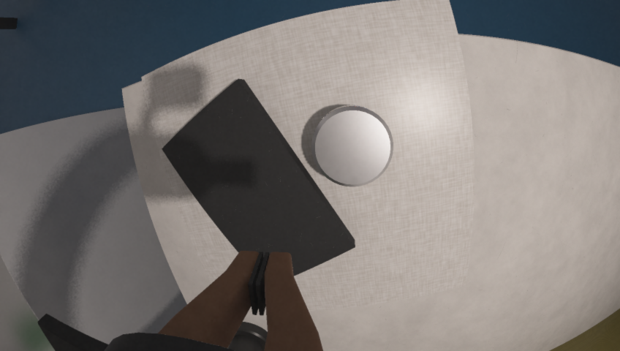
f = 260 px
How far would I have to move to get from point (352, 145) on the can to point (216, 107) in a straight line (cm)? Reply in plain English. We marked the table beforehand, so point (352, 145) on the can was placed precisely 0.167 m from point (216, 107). Straight line: 16.7 cm.
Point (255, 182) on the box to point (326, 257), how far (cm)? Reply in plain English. 13.9 cm
